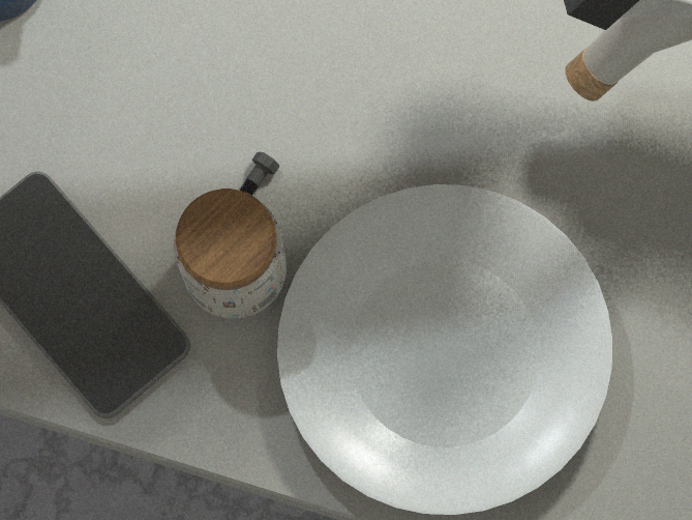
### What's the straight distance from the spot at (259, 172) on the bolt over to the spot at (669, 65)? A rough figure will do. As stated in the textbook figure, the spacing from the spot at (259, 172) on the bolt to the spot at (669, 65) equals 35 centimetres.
35 centimetres.

